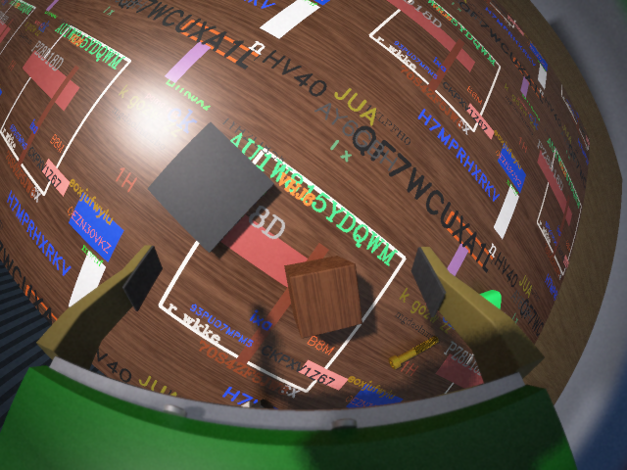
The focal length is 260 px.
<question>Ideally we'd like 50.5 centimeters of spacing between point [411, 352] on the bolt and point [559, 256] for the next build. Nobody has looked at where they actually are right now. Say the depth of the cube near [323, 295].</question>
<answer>14.8 centimeters</answer>
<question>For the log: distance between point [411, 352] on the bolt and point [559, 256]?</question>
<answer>30.1 centimeters</answer>
